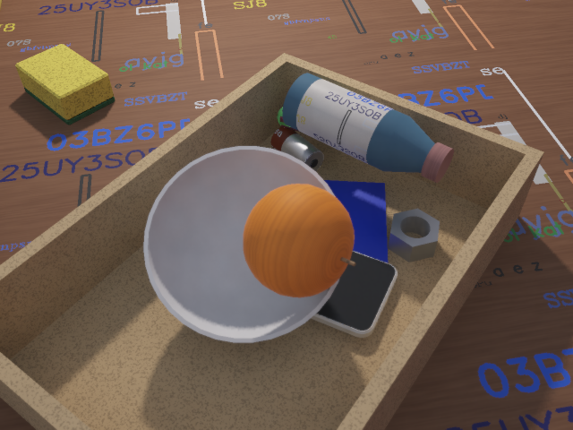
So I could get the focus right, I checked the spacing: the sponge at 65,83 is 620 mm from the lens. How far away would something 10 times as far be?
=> 6200 mm
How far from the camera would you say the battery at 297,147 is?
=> Around 558 mm
